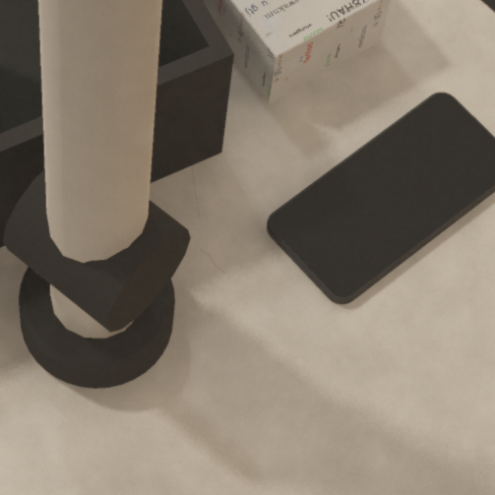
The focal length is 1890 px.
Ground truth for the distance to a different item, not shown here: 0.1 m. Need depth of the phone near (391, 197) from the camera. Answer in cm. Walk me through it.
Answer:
Actual size ≈ 7.6 cm
Opposite edges: (357, 151), (427, 242)
Size in pixels = √((427 - 357)² + (242 - 151)²) = 115 px
Distance from the camera = focal length × actual size / size in pixels = 1890 × 7.6 / 115 = 124.9 cm
